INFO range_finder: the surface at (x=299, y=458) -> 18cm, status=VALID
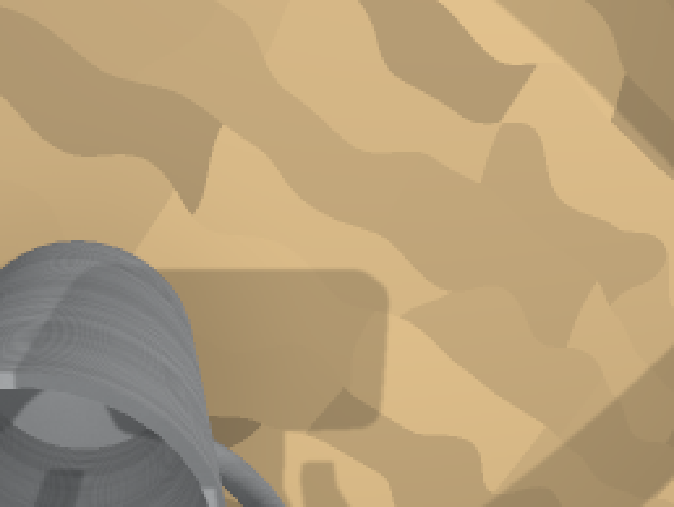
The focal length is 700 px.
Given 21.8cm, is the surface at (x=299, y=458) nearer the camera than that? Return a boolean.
True
